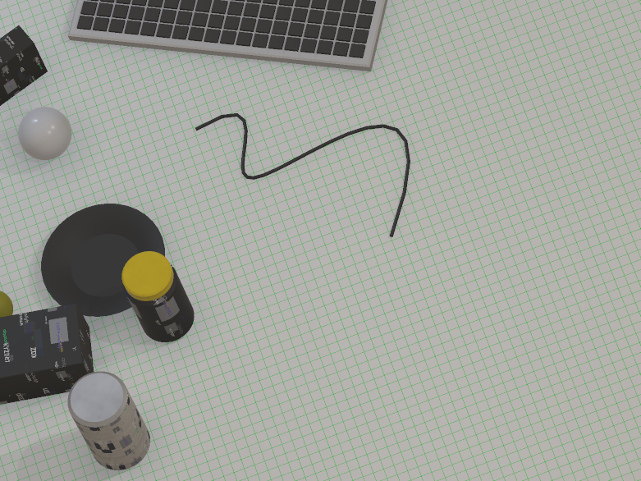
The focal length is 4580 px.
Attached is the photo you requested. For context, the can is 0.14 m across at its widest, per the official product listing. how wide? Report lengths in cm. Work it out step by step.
Physical size ≈ 14.0 cm, as given
There's nothing to calculate: the width is 14.0 cm.
